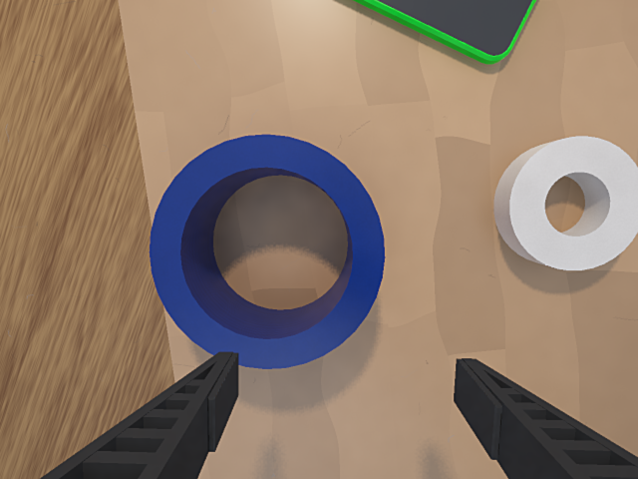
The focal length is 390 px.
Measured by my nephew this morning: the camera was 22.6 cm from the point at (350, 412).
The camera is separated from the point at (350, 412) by 22.6 cm.
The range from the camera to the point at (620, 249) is 19.4 cm.
